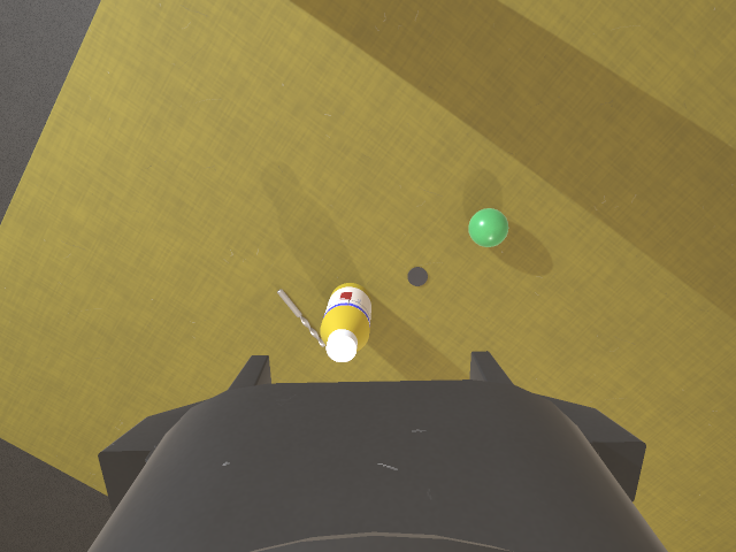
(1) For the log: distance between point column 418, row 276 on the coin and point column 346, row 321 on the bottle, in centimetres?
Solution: 12.4 centimeters
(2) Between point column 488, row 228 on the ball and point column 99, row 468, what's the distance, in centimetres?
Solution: 64.3 centimeters
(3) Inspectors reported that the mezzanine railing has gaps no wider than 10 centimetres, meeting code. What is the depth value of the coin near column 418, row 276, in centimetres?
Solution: 52.2 centimeters
